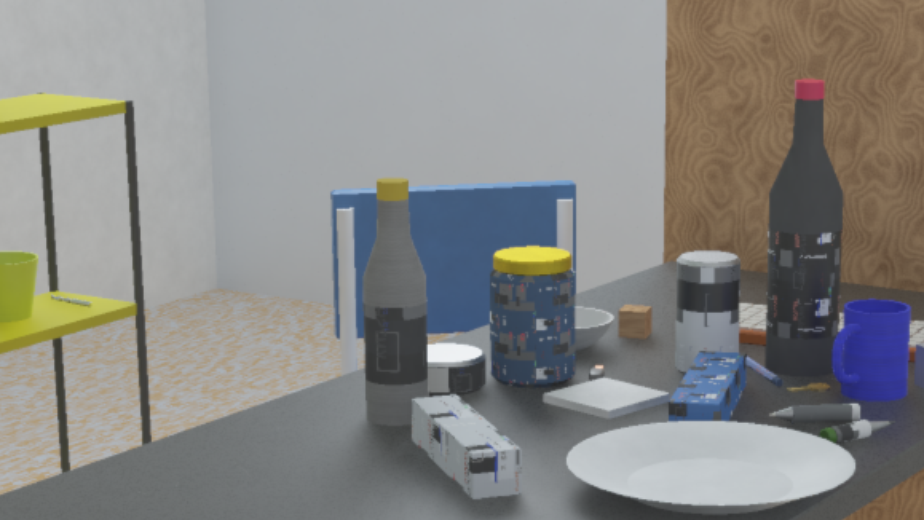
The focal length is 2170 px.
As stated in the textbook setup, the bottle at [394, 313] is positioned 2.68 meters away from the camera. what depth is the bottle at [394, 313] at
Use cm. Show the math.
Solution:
Distance from the camera ≈ 268.0 cm (as stated)
No estimate is needed, so the answer is 268.0 cm.
